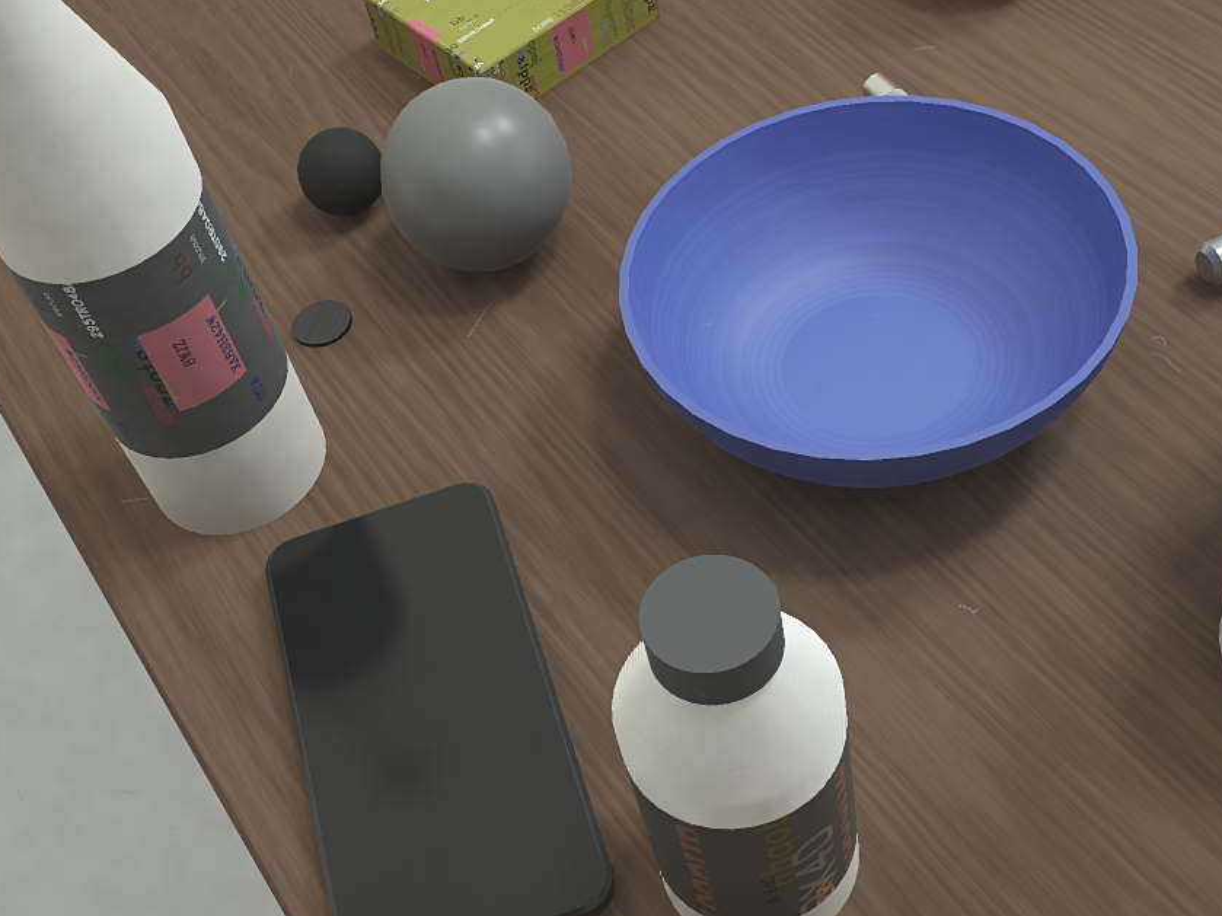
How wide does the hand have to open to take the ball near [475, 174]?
6.4 centimeters.

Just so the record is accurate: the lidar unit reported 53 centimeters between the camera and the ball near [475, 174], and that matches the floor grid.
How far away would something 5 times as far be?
265 centimeters.

